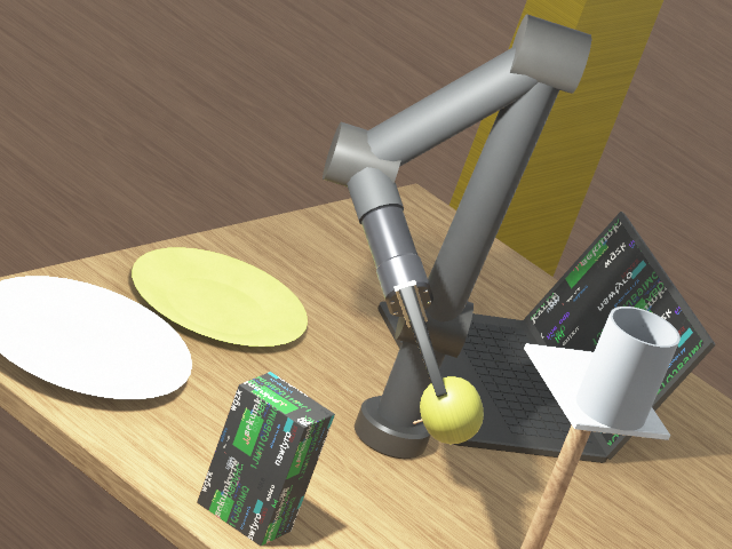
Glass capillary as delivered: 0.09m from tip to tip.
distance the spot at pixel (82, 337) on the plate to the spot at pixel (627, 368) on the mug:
0.77m
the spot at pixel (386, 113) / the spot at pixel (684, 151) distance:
0.71m
